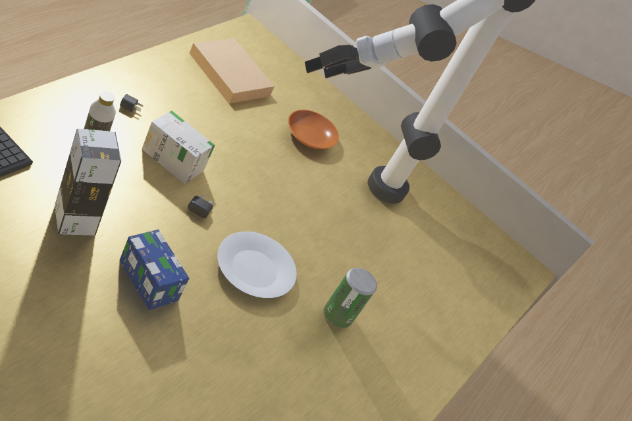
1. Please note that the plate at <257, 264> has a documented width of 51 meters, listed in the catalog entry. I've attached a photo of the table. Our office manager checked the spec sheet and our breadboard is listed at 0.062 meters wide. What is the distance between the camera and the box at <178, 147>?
1.8 meters
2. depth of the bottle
1.75 meters
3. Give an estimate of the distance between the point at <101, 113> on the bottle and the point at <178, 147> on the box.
0.17 meters
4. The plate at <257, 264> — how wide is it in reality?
That 51 meters doesn't fit this picture. I'd estimate 0.17 meters.
